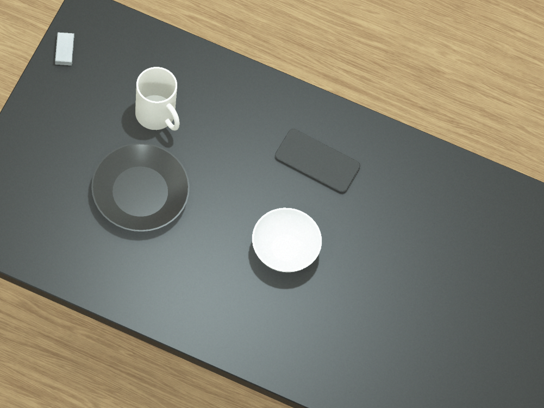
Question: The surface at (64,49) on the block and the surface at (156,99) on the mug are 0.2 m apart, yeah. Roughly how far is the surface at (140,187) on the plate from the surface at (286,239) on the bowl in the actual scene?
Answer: 0.3 m

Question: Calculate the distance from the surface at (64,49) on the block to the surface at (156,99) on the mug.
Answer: 0.2 m

